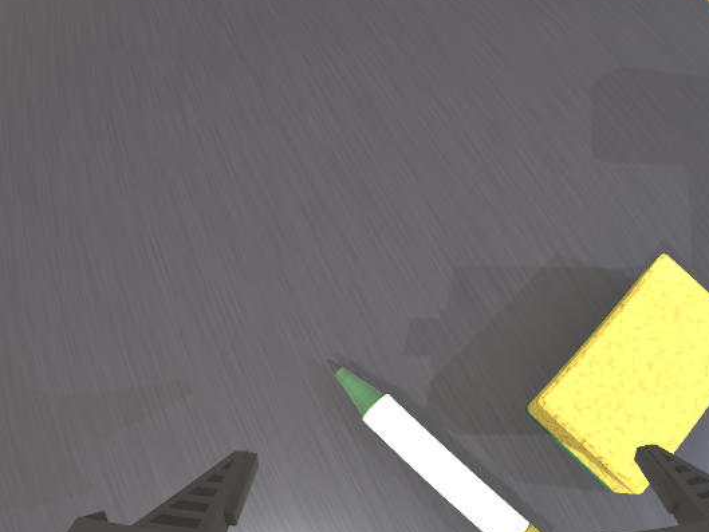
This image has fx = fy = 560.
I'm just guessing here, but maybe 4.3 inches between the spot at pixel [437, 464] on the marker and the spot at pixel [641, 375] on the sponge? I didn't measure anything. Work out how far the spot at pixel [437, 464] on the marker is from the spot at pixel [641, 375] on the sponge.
3.7 inches.
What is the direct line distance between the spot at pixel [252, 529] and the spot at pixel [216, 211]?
6.5 inches.
